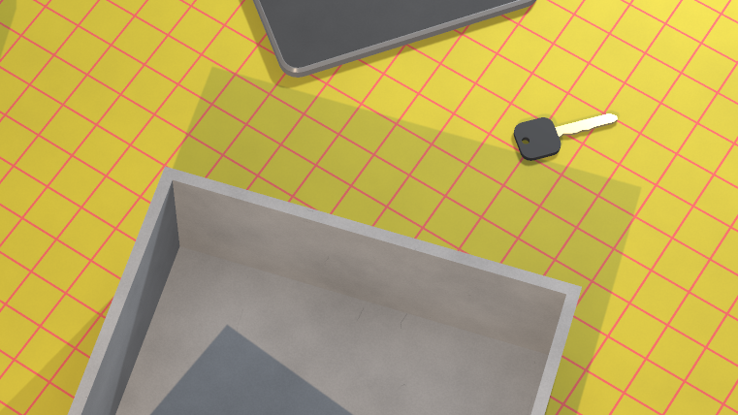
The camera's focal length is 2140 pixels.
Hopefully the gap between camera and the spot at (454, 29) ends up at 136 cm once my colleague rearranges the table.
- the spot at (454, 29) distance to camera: 112 cm.
